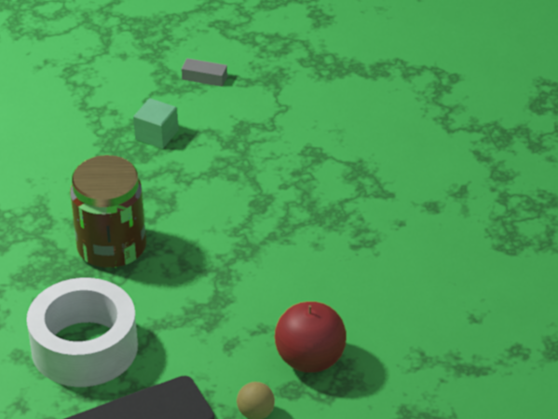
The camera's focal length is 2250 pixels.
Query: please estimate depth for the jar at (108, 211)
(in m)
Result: Maybe 2.38m.
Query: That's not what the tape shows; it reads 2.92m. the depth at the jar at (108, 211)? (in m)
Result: 2.92m, as you mentioned.
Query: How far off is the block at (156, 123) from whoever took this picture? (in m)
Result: 3.14m.
